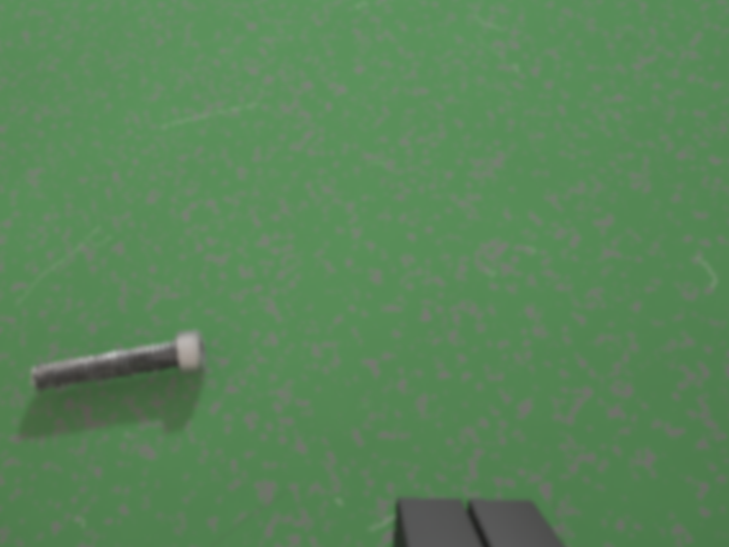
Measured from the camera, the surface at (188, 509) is 0.125 metres away.
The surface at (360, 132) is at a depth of 0.165 metres.
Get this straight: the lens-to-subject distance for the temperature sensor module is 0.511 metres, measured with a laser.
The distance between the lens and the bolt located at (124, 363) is 0.131 metres.
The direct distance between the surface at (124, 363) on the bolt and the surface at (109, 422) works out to 0.014 metres.
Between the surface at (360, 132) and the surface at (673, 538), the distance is 0.107 metres.
